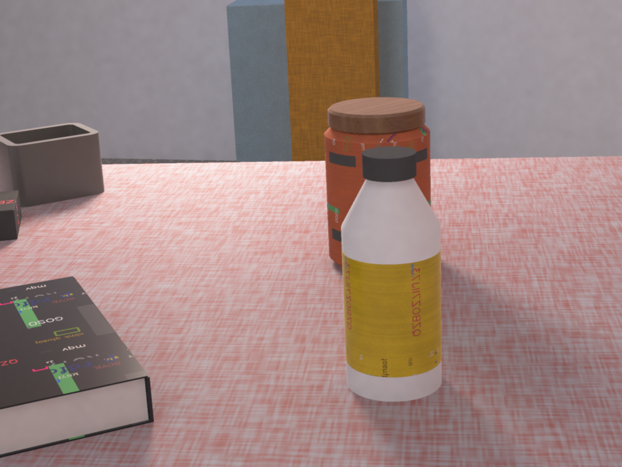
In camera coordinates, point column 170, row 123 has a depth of 439.8cm.
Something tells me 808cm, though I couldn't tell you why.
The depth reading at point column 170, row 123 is 439.8cm.
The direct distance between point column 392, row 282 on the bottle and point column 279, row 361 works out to 11.6cm.
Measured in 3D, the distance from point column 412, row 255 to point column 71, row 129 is 62cm.
